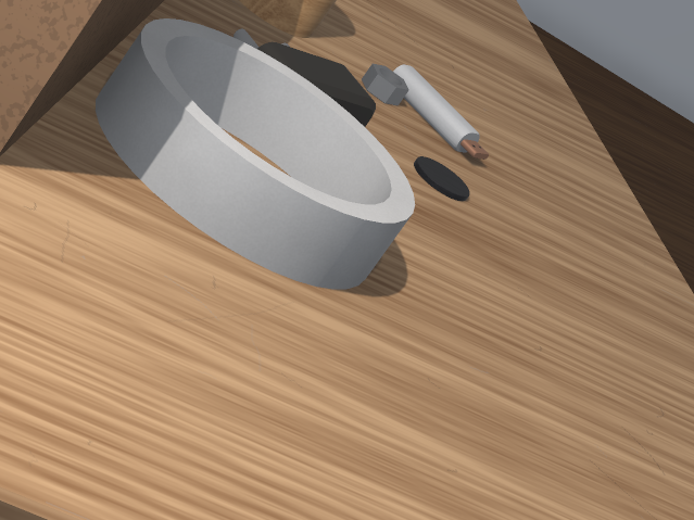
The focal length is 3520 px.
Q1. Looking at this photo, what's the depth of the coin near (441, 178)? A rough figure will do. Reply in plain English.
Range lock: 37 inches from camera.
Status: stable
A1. I'll go with the given 37 inches.

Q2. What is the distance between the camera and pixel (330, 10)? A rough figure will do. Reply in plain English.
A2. The depth is 40 inches.

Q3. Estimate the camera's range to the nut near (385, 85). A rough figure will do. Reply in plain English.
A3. 38 inches.

